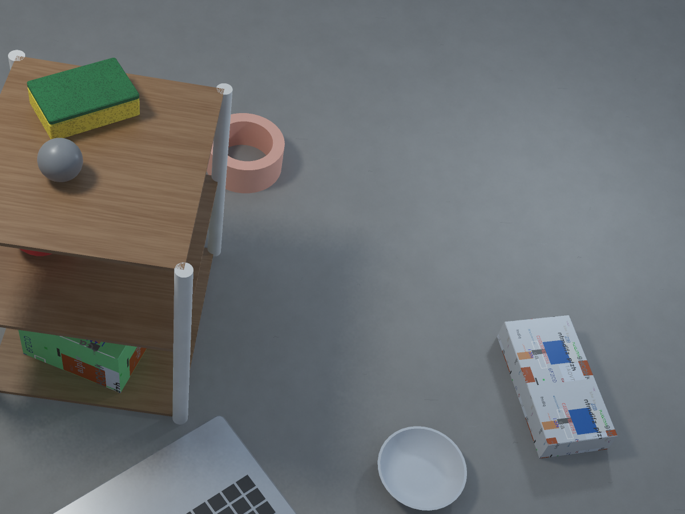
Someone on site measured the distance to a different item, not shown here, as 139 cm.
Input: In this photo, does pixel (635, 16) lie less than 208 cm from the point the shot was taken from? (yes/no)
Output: Yes.
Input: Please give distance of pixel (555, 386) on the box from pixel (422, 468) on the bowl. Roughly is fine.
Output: 20 cm.
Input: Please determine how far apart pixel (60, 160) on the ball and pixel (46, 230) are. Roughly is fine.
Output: 7 cm.
